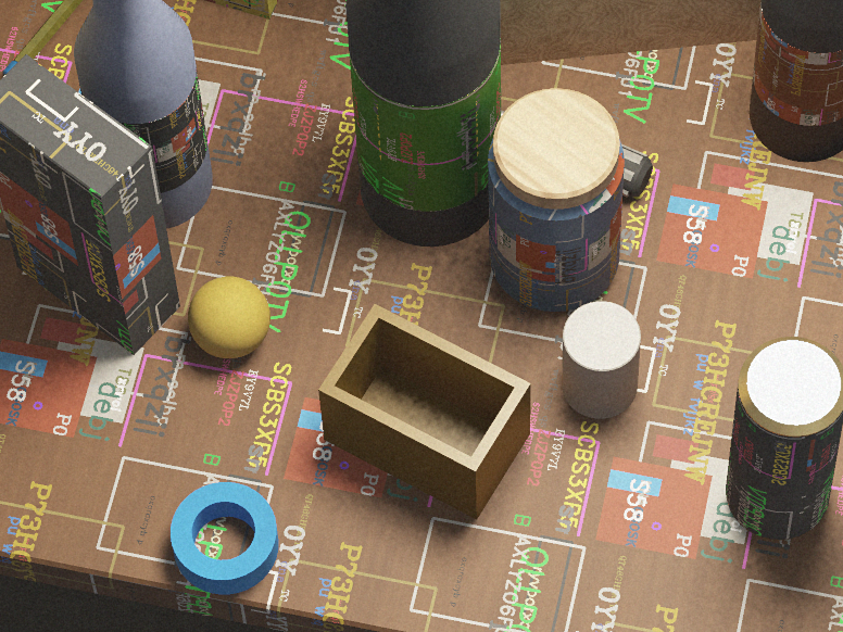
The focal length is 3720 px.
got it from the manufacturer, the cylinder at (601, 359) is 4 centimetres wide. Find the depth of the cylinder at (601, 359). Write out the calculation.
Physical size = 4.0 cm (from the question)
Opposite edges: (563, 358), (639, 361)
Apparent size = √((639 - 563)² + (361 - 358)²) = 76 px
Depth = focal length × physical size / apparent size = 3720 × 4.0 / 76 = 195.8 cm
